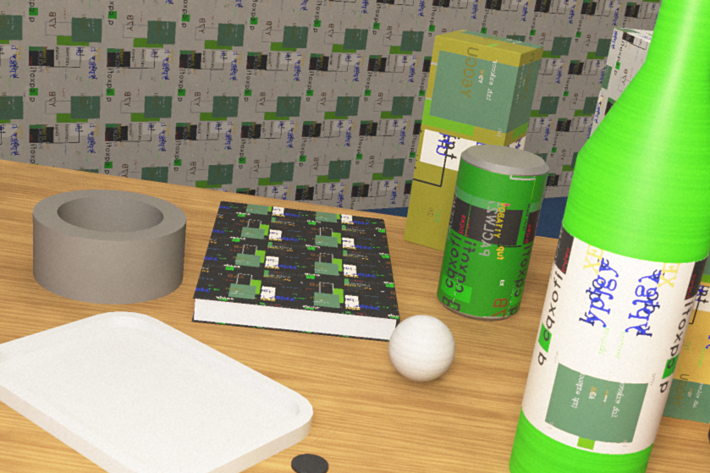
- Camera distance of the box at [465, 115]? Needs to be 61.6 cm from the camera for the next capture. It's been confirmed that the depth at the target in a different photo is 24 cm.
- About 86.4 cm.
